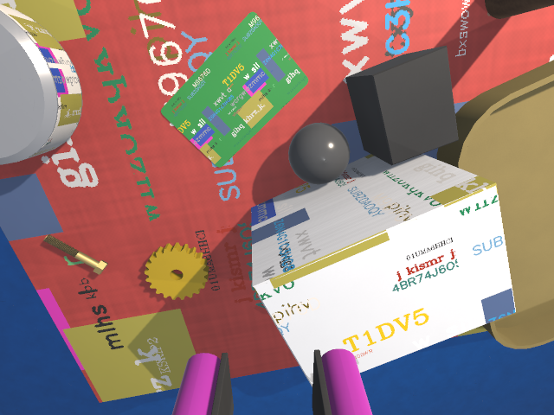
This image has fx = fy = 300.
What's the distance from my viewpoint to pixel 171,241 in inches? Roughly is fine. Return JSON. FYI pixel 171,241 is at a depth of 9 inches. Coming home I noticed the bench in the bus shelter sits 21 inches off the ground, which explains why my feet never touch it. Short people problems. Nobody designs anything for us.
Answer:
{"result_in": 9}
